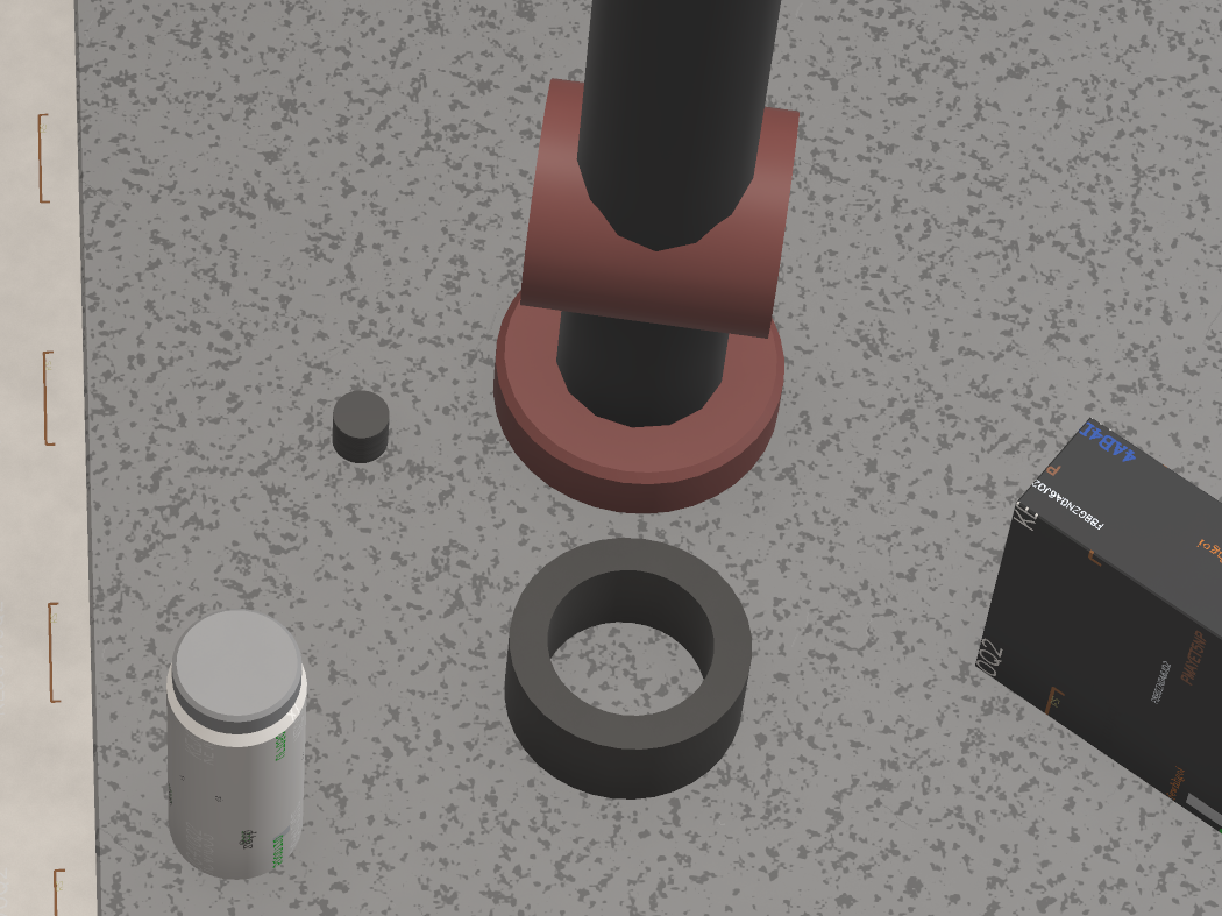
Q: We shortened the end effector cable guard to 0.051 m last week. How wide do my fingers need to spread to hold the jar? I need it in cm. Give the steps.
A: Distance from the camera ≈ 229.6 cm
Edge pixels: (168, 744), (304, 744)
Size in the image = 304 - 168 = 136 px
Focal length ≈ 5290 px
Physical size = distance from the camera × size in the image / focal length = 229.6 × 136 / 5290 = 5.9 cm
